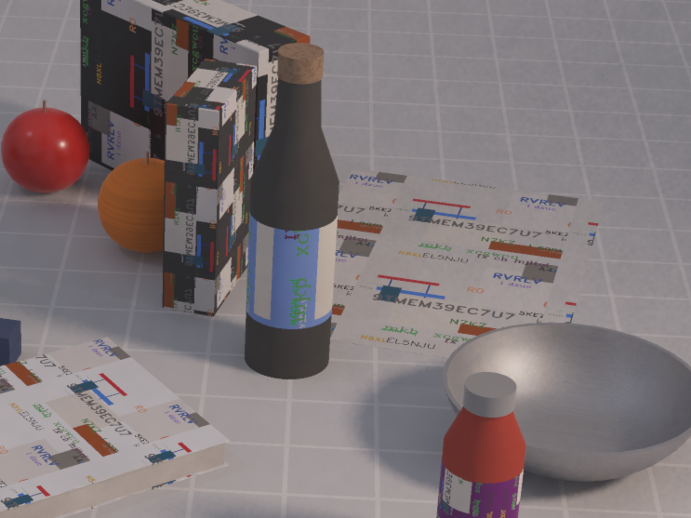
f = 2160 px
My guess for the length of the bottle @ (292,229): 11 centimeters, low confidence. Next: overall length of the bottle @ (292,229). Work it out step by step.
Distance ≈ 145.9 cm
Edge pixels: (287, 379), (300, 42)
Apparent size = √((300 − 287)² + (379 − 42)²) = 337 px
Physical size = distance × apparent size / focal length = 145.9 × 337 / 2160 = 22.8 cm
